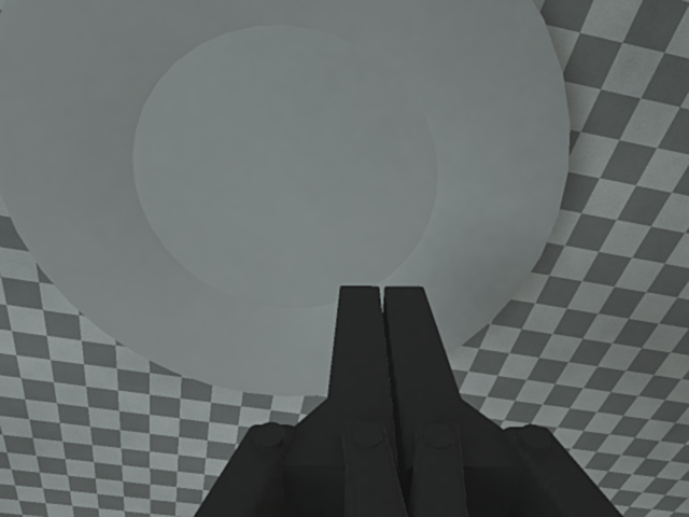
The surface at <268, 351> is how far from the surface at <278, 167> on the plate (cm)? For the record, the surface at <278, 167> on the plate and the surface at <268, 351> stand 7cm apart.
7
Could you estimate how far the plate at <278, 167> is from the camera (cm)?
15
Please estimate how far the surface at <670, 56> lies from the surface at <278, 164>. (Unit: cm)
11
